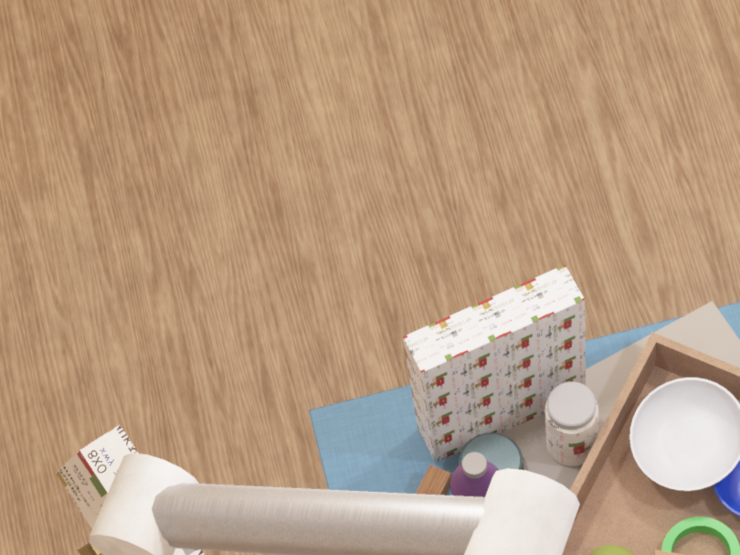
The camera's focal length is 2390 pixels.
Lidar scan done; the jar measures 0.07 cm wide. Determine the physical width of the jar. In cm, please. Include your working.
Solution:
0.07 cm can't be right, so I'll go by the picture.
Distance ~ 307.4 cm
Endpoints: (545, 423), (597, 423)
Apparent size = 597 - 545 = 52 px
Real size = distance * apparent size / focal length = 307.4 * 52 / 2390 = 6.7 cm
